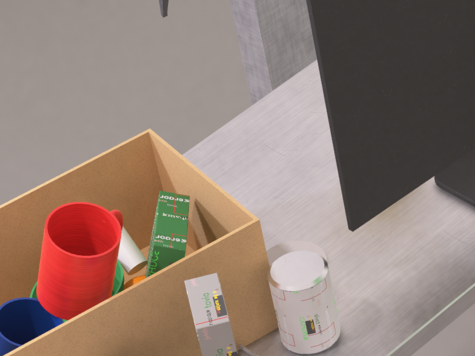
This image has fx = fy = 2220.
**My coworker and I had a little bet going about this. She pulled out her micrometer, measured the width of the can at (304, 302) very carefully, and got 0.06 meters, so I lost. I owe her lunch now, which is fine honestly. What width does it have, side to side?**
0.06 meters

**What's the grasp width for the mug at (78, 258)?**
0.07 meters

